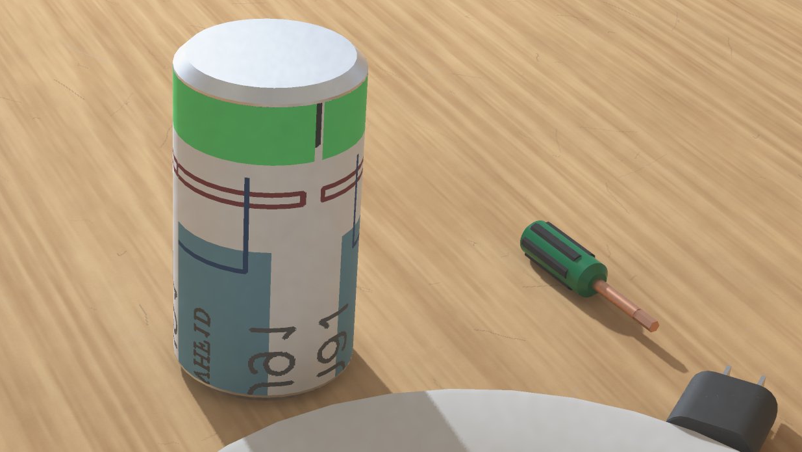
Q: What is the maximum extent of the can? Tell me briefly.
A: Around 0.133 meters, longest side.
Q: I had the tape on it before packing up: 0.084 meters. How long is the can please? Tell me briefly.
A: 0.084 meters end to end.
